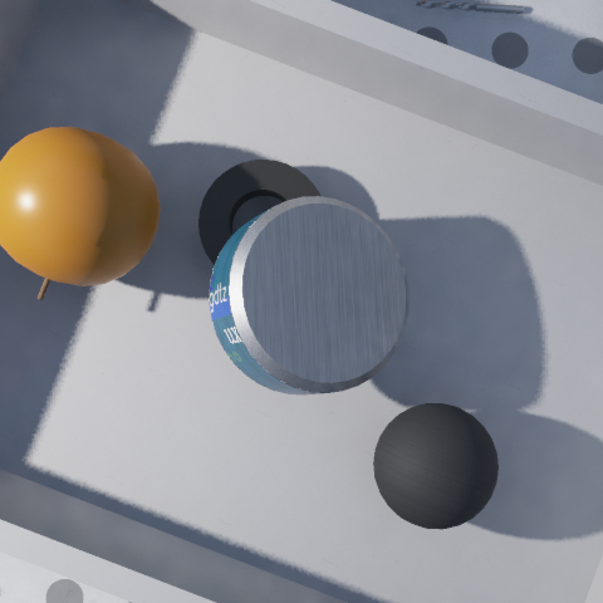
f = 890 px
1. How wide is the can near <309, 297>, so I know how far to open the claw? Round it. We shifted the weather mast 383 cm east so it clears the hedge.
9 cm
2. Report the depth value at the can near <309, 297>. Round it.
37 cm
